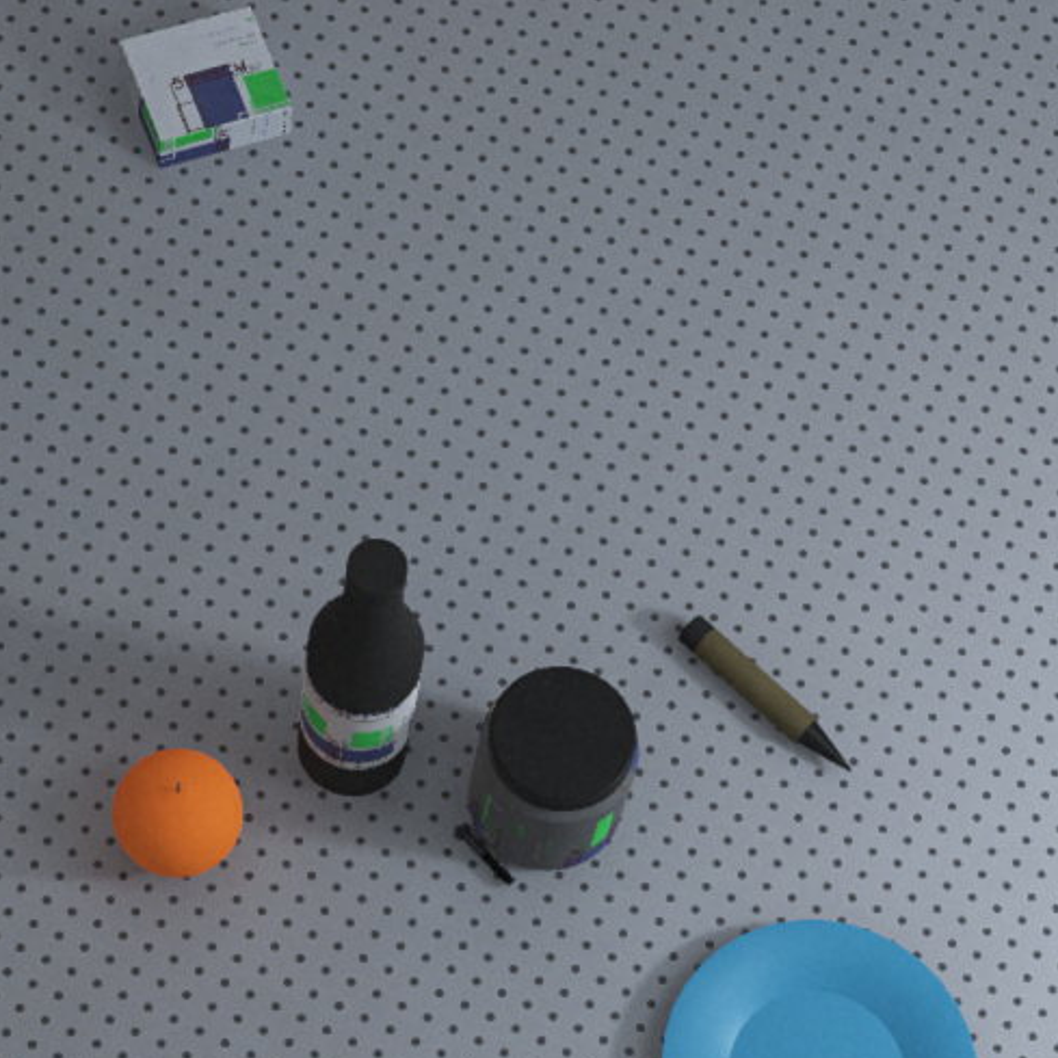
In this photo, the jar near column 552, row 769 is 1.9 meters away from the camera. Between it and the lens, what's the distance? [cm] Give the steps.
Depth = 190.0 cm (as stated)
So the depth is 190.0 cm.
